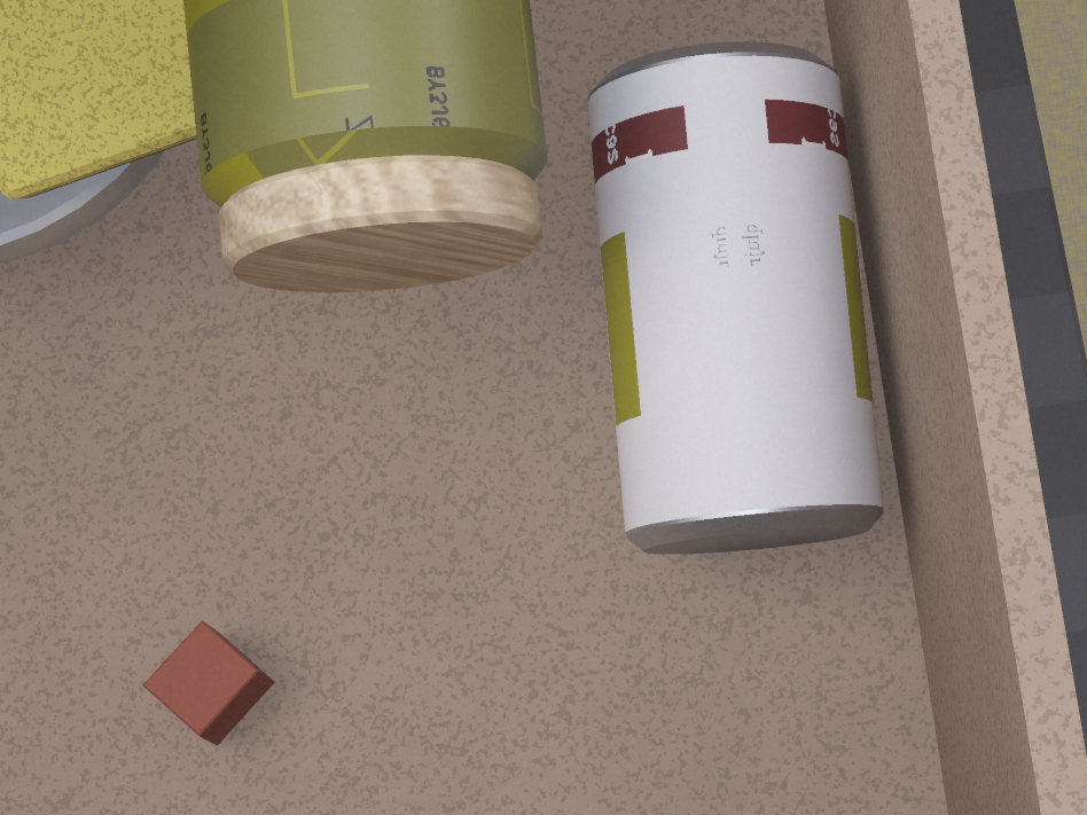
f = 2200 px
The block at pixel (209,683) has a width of 2.4 cm.
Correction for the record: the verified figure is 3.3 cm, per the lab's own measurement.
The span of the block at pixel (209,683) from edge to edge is 3.3 cm.
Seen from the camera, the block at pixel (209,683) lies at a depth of 75.9 cm.
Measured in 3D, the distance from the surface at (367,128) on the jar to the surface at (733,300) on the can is 14.1 cm.
